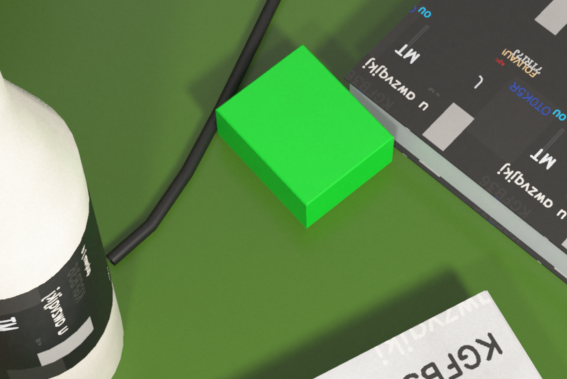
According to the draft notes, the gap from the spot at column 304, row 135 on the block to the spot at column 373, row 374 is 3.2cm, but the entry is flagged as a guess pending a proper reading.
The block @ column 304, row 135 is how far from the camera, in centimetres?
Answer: 67cm from the camera.
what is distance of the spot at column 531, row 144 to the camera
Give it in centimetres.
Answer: Maybe 66.5cm.
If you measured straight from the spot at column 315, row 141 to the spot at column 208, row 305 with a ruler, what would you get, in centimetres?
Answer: About 7.1cm.
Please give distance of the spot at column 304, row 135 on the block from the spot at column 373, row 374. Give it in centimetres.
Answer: The distance is about 9.5cm.
